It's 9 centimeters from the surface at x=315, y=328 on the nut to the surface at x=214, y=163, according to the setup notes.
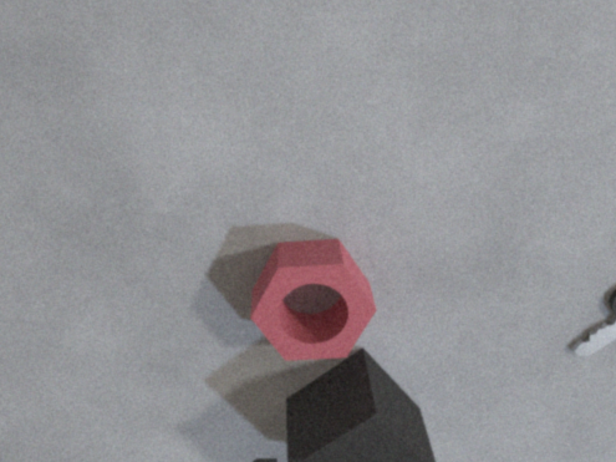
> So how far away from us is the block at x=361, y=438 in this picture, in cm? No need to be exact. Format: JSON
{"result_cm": 29}
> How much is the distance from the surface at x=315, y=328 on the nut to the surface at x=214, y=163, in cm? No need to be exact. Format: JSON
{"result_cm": 9}
